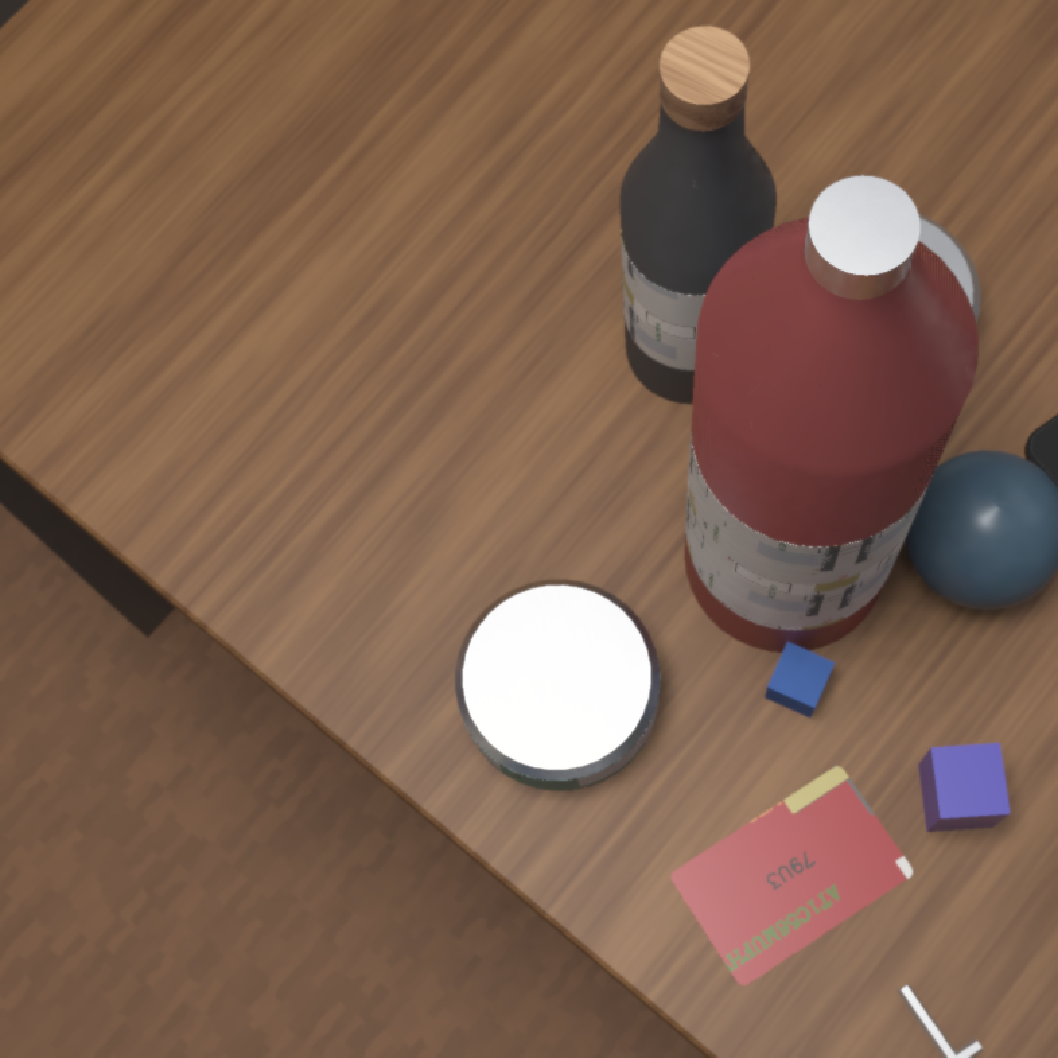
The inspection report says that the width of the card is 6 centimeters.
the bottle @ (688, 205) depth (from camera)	73 centimeters.
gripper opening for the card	6 centimeters.
